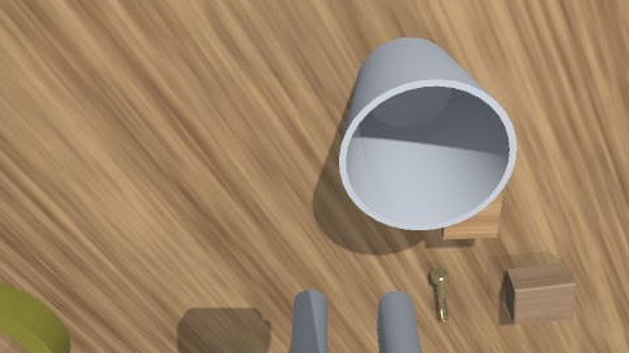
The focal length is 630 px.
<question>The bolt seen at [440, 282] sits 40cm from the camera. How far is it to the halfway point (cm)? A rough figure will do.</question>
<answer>20cm.</answer>
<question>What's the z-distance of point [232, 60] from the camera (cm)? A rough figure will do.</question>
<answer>33cm.</answer>
